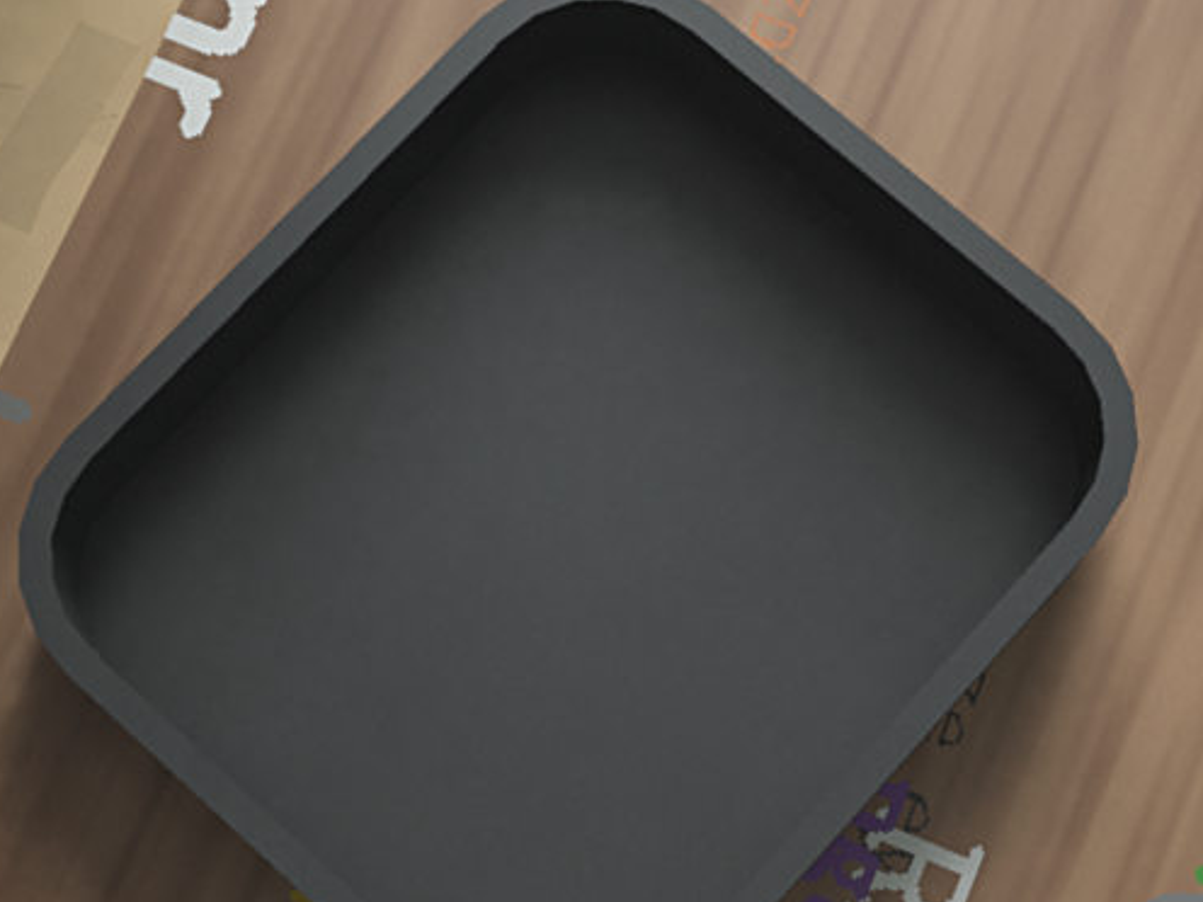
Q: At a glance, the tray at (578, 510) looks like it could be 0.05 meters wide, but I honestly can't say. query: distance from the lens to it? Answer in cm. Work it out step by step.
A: Actual span: about 11.3 cm
Opposite edges: (261, 852), (883, 149)
Span in the image = sqrt((883 - 261)^2 + (852 - 149)^2) = 939 px
Focal length: about 2490 px
Depth = focal length * actual span / span in the image = 2490 * 11.3 / 939 = 30.0 cm
